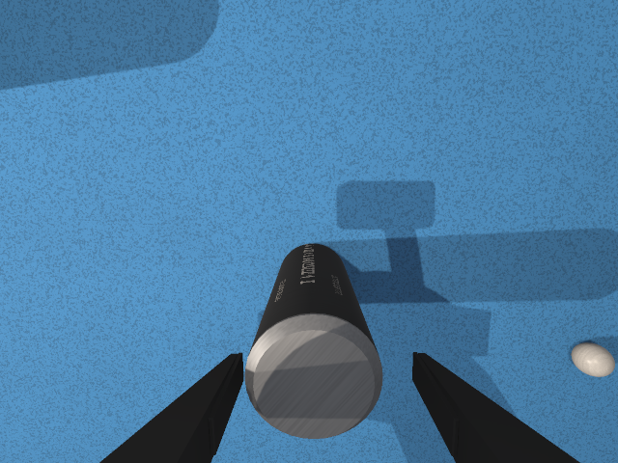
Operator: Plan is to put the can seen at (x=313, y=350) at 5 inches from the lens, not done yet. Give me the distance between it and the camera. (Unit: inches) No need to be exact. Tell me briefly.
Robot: The can seen at (x=313, y=350) sits 4 inches from the camera.
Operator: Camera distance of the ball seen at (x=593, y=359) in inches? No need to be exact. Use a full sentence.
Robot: The ball seen at (x=593, y=359) has a depth from the camera of 9 inches.
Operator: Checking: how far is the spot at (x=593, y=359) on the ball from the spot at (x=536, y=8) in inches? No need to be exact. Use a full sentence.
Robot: Going straight from the spot at (x=593, y=359) on the ball to the spot at (x=536, y=8) covers 10 inches.
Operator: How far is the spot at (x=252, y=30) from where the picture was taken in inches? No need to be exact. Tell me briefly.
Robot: The camera depth at the spot at (x=252, y=30) is 8 inches.
